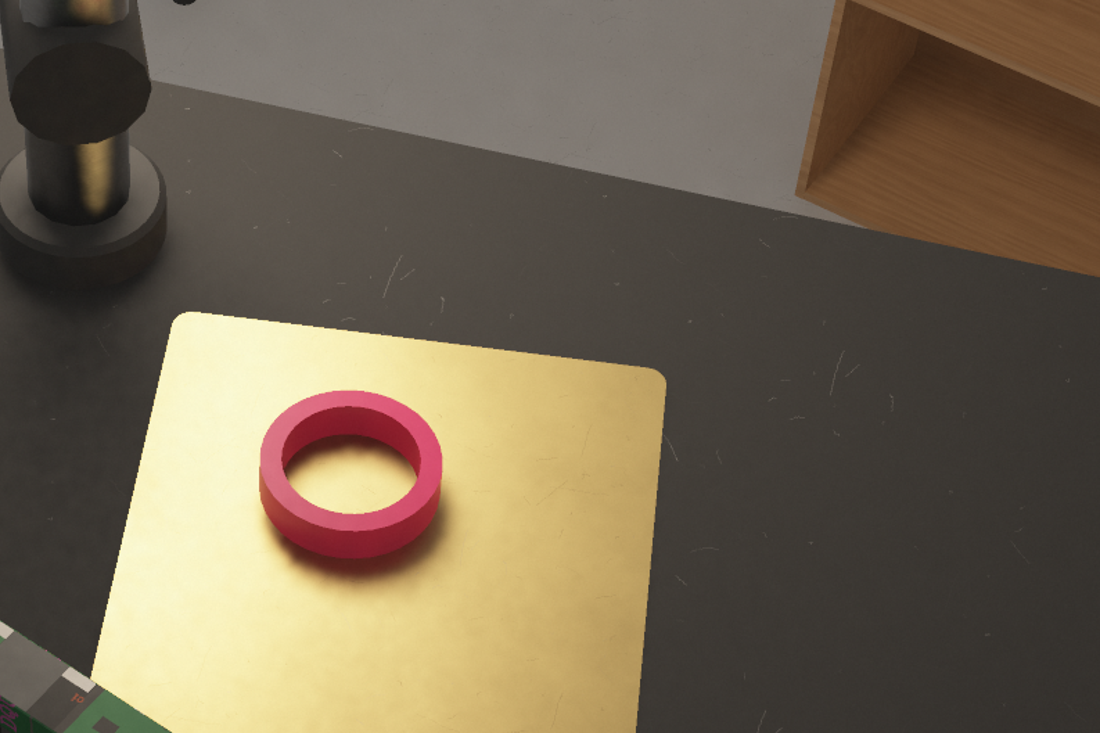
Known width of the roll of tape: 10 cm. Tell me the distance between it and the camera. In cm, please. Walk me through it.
Real span ~ 10.0 cm (as stated)
Edges: (259, 473), (441, 473)
Span in pixels = 441 - 259 = 182 px
Focal length ~ 3080 px
Depth = focal length * real span / span in pixels = 3080 * 10.0 / 182 = 169.2 cm
